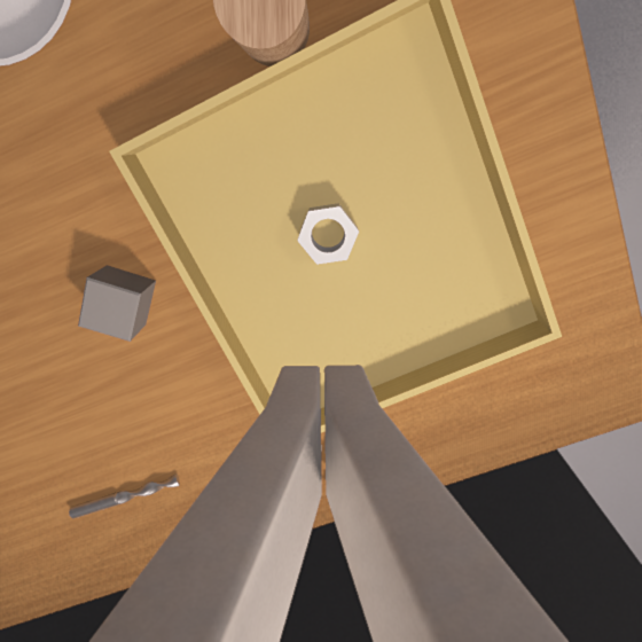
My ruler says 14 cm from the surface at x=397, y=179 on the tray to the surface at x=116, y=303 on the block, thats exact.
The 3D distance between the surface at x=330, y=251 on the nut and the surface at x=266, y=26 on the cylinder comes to 10 cm.
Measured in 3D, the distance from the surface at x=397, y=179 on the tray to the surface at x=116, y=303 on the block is 14 cm.
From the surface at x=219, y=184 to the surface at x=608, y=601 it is 46 cm.
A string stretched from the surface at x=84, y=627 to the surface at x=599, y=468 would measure 88 cm.
